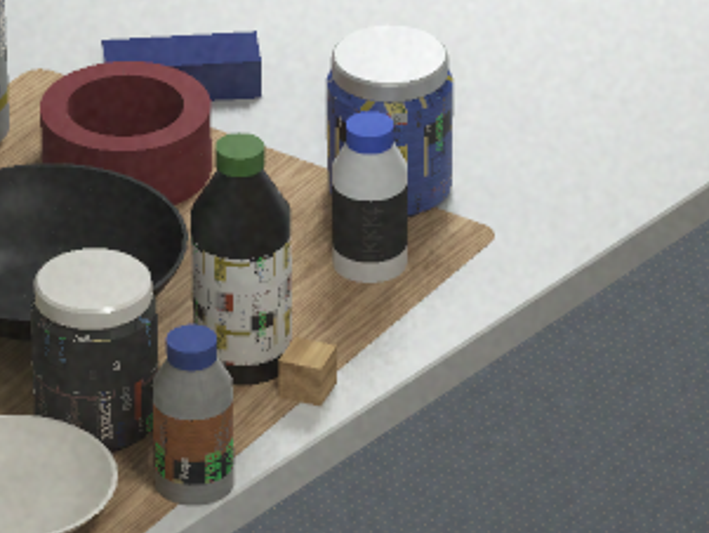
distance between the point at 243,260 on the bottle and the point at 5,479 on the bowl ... 0.2 m
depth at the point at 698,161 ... 3.94 m
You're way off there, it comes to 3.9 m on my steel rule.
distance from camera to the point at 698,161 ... 3.9 m
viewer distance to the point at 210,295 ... 3.66 m
